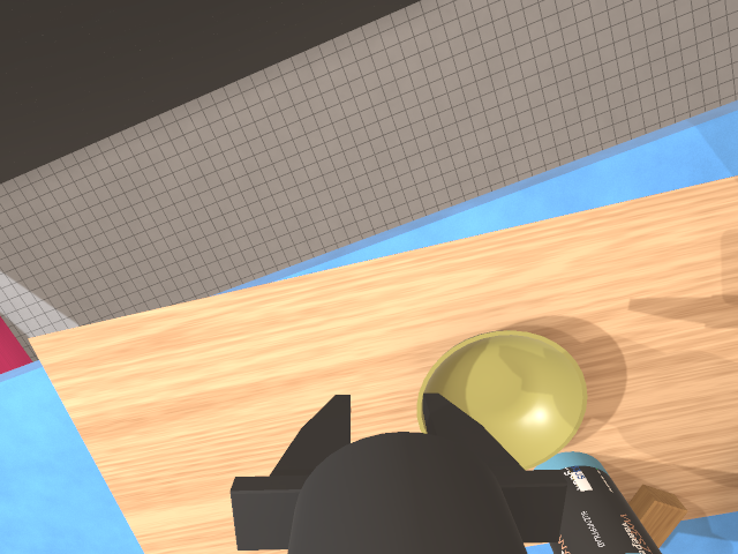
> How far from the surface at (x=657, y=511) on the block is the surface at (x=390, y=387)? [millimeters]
Roughly 225 mm.
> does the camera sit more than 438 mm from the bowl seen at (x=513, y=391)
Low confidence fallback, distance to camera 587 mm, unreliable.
no
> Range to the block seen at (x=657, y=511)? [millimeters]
About 334 mm.
